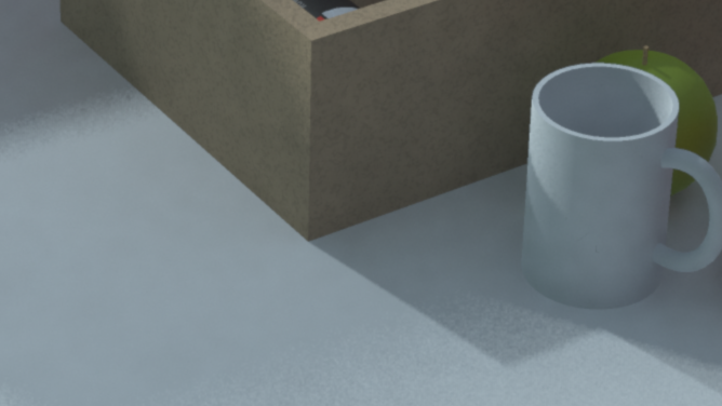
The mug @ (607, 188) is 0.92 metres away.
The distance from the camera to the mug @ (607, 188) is 0.92 metres.
